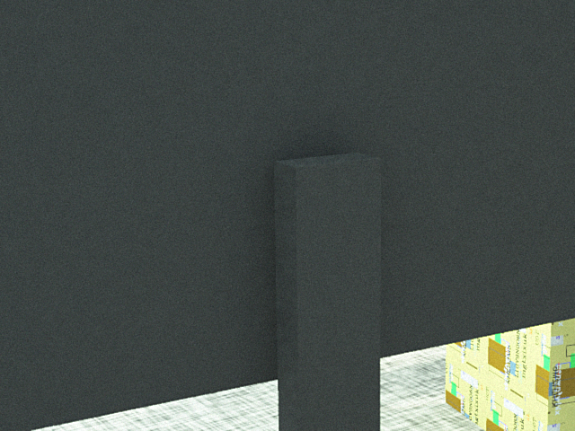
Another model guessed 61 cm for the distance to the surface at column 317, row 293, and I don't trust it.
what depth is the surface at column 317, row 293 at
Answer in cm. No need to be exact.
~63 cm
